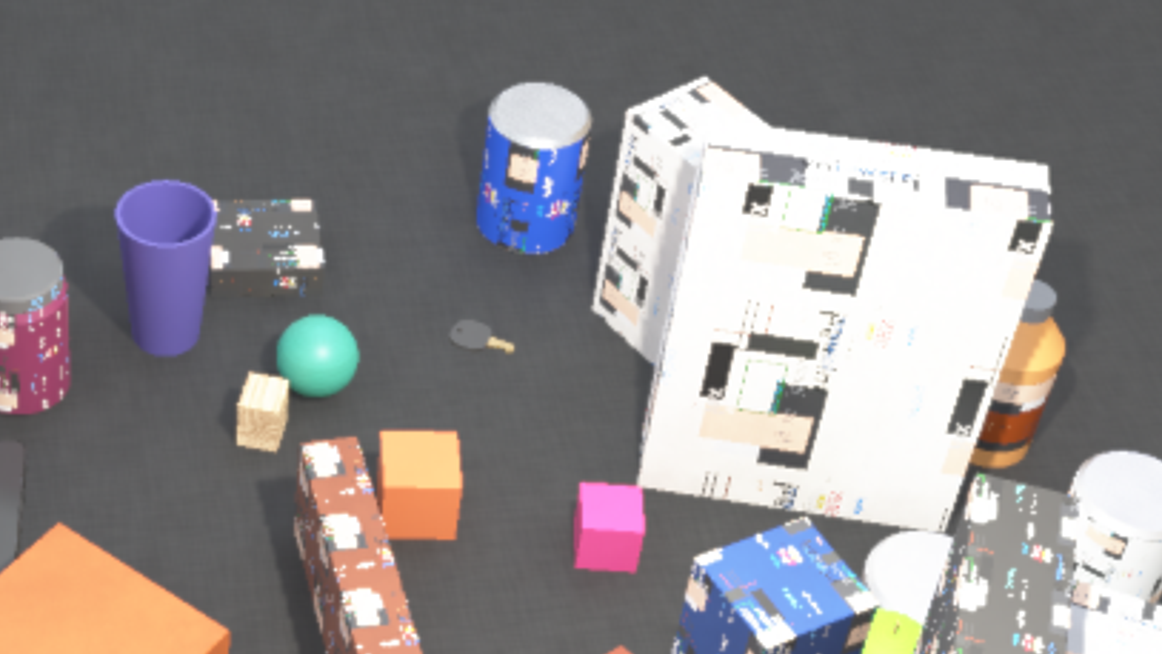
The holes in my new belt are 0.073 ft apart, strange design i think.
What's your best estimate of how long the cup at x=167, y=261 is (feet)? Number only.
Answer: 0.4
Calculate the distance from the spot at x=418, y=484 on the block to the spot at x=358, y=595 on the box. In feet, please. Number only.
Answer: 0.4
